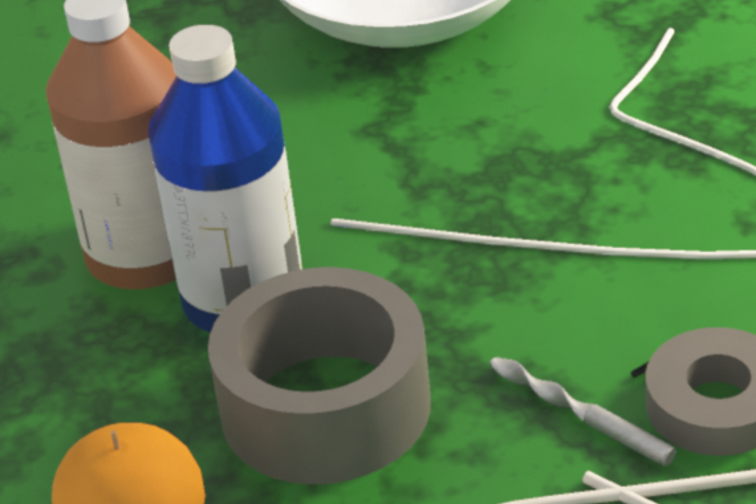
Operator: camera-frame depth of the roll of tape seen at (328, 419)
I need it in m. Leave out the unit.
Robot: 1.001
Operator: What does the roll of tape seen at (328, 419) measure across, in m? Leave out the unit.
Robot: 0.101
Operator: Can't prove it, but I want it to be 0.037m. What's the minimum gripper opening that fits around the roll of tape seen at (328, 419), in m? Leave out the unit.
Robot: 0.101
